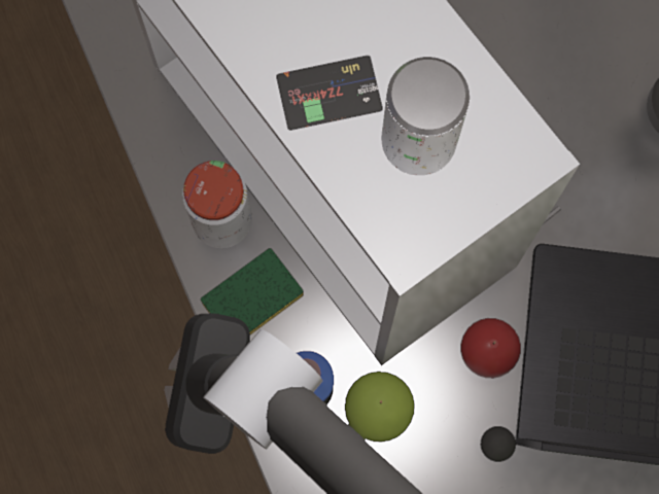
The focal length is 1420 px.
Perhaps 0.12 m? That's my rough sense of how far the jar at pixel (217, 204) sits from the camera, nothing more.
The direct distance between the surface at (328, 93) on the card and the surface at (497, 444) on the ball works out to 0.5 m.
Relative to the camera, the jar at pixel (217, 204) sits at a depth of 1.51 m.
